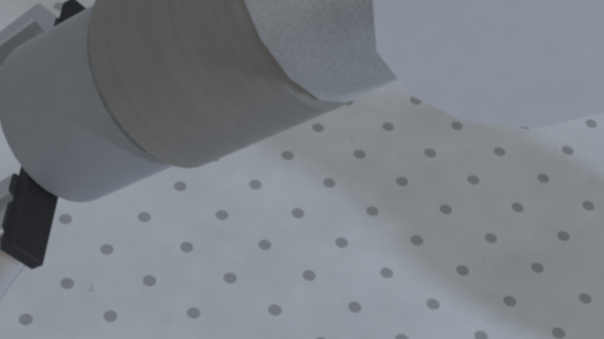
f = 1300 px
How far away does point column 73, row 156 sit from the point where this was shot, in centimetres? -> 39.4 cm.
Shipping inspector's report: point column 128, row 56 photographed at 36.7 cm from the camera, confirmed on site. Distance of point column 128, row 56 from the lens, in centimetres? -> Depth: 36.7 cm.
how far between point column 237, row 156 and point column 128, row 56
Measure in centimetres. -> I get 40.5 cm.
